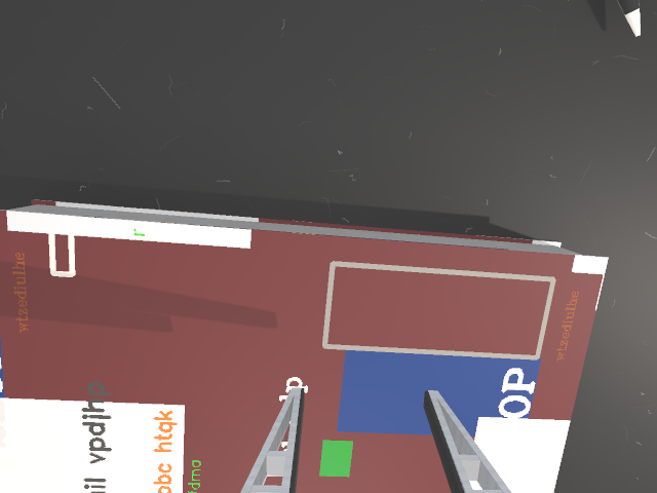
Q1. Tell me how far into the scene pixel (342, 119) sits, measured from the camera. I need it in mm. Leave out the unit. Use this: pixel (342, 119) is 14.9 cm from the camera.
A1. 149

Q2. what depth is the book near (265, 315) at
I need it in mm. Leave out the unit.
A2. 134

